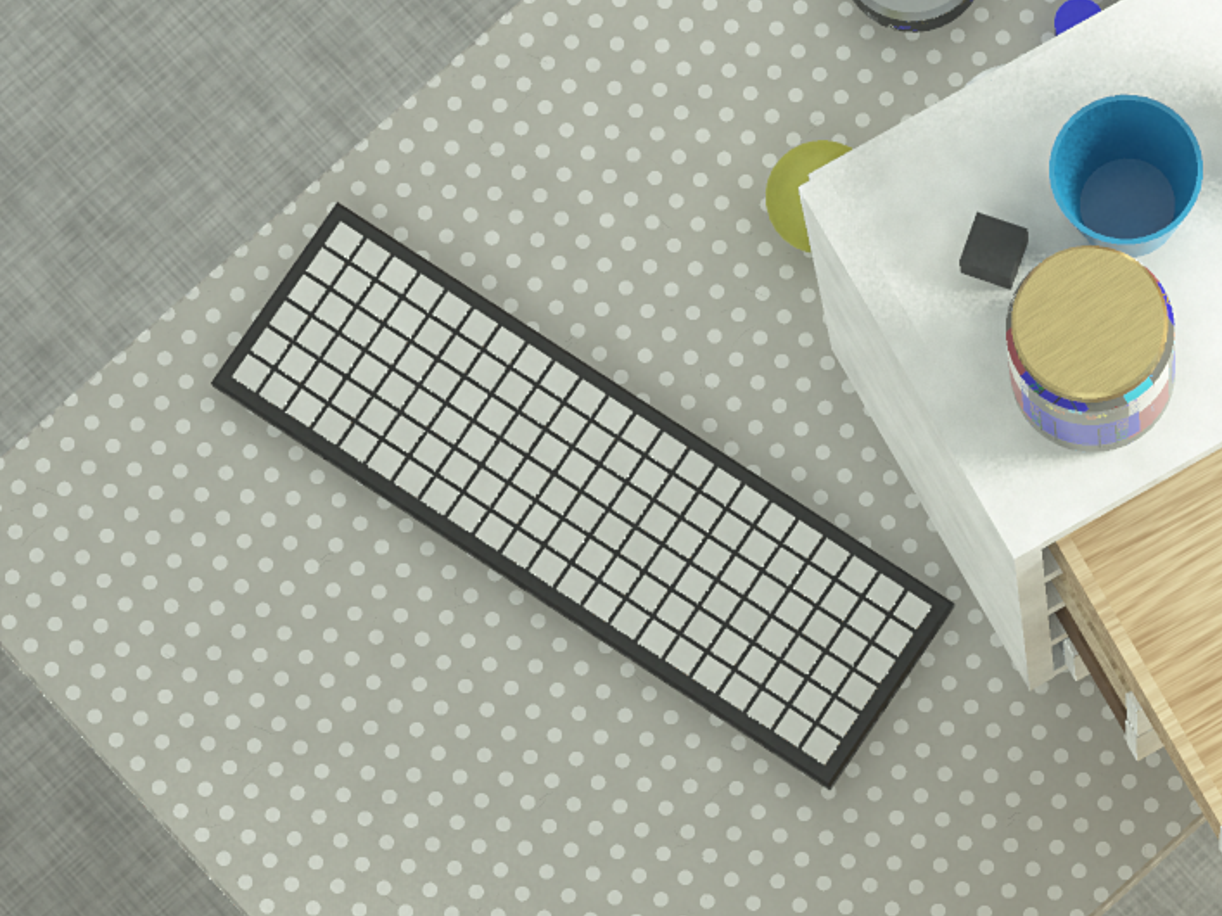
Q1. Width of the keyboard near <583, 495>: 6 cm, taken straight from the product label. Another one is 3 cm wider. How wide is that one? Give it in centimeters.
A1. That would be 9 cm.

